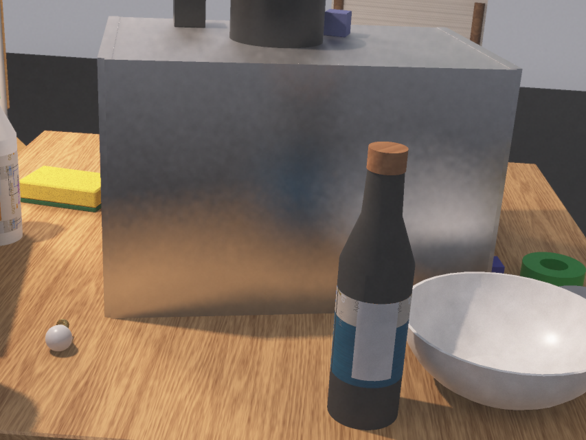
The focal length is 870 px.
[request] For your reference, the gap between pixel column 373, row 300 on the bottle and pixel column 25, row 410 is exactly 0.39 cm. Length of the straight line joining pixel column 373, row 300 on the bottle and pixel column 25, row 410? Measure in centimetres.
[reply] Roughly 29.7 cm. The 0.39 cm figure must have the wrong number or unit.
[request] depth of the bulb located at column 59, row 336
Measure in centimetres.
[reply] approximately 78.3 cm
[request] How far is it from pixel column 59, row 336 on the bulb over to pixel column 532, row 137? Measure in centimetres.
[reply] approximately 369.1 cm
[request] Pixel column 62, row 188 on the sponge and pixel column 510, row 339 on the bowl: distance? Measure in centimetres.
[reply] approximately 59.5 cm
